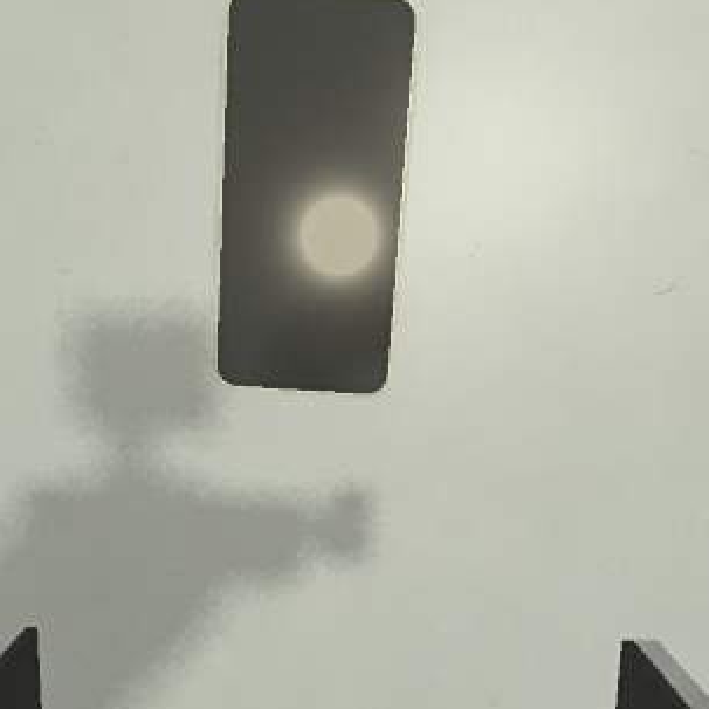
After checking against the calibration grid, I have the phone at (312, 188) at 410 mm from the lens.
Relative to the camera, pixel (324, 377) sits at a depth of 421 mm.
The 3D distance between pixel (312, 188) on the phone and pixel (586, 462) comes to 193 mm.
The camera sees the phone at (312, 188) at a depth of 410 mm.
